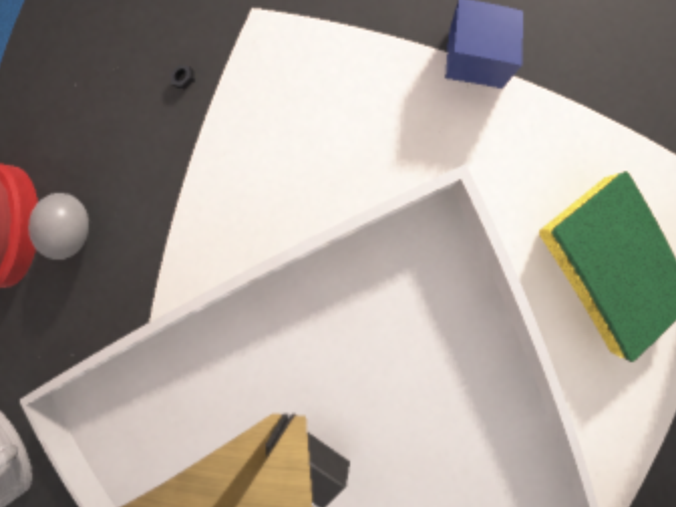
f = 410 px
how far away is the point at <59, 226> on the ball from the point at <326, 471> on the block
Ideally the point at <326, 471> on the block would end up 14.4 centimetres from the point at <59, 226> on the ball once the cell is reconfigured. 19.7 centimetres.
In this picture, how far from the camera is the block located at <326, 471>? 18.5 centimetres.
